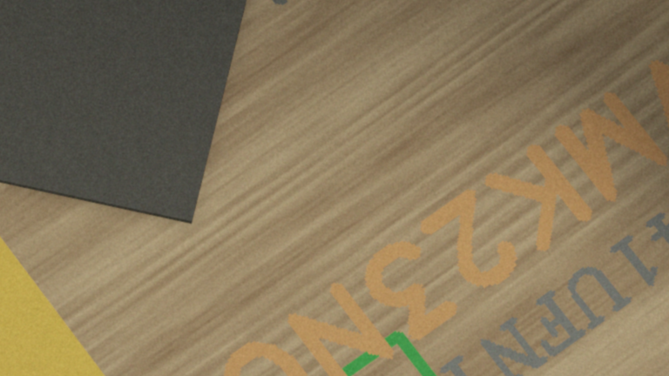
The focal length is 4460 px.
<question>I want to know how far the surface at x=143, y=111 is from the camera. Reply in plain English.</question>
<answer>Close to 1.148 m.</answer>
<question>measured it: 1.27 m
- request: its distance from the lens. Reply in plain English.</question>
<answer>No need to estimate: it's 1.27 m.</answer>
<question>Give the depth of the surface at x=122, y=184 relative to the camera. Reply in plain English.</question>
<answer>1.263 m.</answer>
